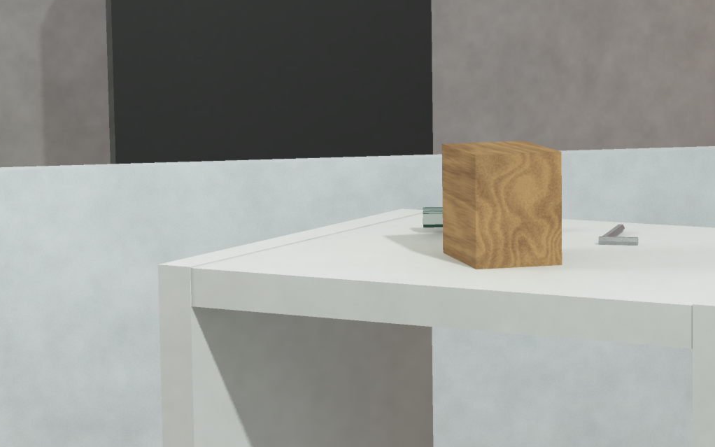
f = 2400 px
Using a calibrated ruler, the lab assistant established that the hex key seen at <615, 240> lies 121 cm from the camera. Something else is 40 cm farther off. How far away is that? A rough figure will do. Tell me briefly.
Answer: It works out to 161 cm.
